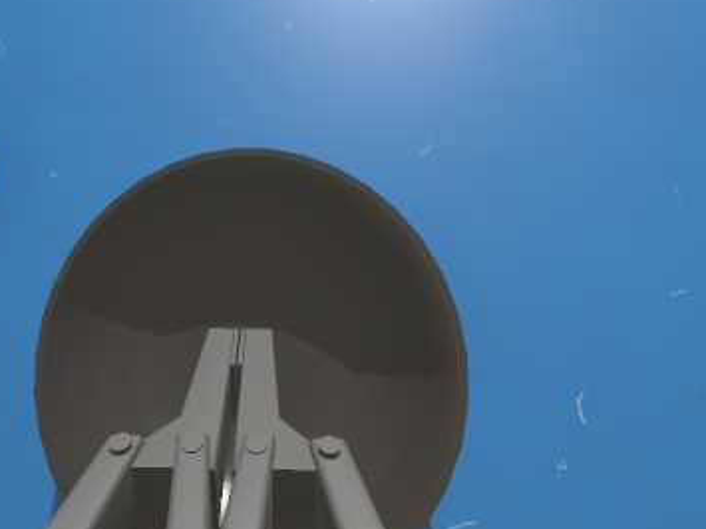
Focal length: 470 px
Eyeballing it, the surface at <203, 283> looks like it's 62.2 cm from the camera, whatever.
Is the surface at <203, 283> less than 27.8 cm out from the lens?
Yep.
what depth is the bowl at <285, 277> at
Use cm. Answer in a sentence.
Relative to the camera, the bowl at <285, 277> sits at a depth of 20 cm.
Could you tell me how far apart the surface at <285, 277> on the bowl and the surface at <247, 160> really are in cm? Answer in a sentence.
Measured point to point, the surface at <285, 277> on the bowl and the surface at <247, 160> are 5.5 cm apart.
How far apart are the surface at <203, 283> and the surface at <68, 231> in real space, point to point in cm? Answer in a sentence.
The surface at <203, 283> and the surface at <68, 231> are 7.4 cm apart.
